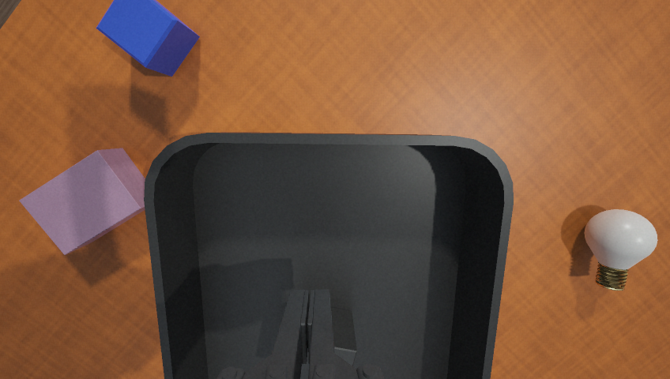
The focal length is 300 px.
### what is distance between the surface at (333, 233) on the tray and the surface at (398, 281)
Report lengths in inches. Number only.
2.1

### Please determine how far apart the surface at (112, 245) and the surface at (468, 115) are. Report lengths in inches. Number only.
9.2

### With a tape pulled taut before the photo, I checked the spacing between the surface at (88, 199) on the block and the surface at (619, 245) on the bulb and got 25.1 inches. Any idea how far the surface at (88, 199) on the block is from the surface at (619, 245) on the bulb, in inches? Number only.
25.1

